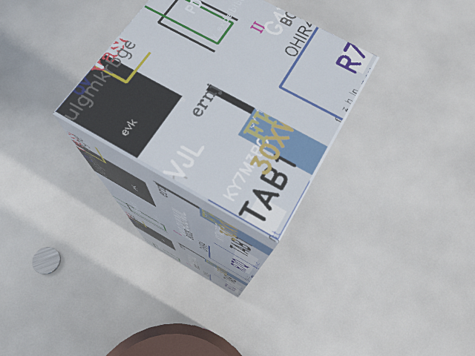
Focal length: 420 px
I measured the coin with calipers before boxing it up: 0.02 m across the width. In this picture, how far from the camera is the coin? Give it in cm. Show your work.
Physical size ~ 2.0 cm, as given
Edges: (32, 260), (60, 260)
Size in pixels = 60 - 32 = 28 px
Depth = focal length * physical size / size in pixels = 420 * 2.0 / 28 = 30.0 cm
